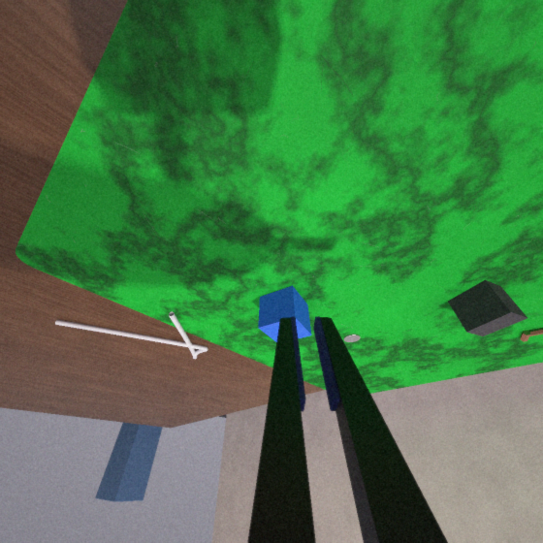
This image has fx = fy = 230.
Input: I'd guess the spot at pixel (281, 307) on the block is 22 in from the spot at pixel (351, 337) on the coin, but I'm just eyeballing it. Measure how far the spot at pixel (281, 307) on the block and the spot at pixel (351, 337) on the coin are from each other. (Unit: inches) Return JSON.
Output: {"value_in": 5.1}
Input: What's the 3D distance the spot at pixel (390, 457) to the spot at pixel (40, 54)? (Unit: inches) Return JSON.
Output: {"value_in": 7.4}
